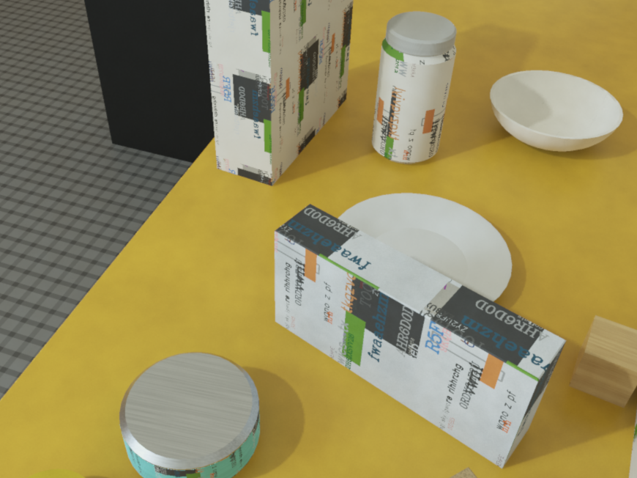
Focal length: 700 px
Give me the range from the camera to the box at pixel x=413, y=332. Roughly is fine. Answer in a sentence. Relative to the camera, the box at pixel x=413, y=332 sits at a depth of 42 cm.
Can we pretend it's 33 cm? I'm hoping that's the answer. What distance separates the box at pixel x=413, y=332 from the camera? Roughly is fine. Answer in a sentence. The distance from the camera to the box at pixel x=413, y=332 is 42 cm.
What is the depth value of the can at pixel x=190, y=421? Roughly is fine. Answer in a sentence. The camera is separated from the can at pixel x=190, y=421 by 42 cm.
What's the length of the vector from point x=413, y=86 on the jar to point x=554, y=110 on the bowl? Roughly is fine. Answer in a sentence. Measured point to point, point x=413, y=86 on the jar and point x=554, y=110 on the bowl are 22 cm apart.
